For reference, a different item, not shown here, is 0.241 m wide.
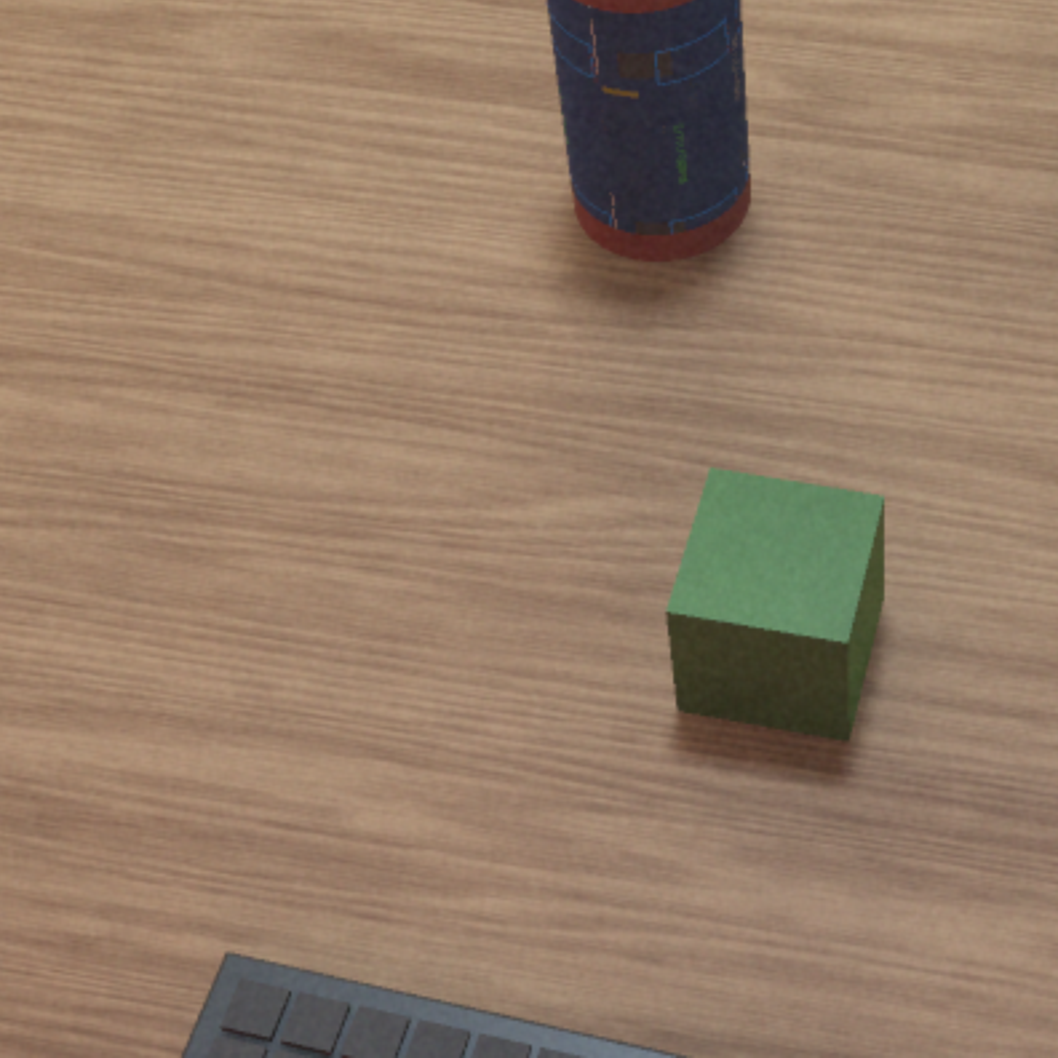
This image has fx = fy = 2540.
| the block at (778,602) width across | 0.066 m. |
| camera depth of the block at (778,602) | 0.798 m. |
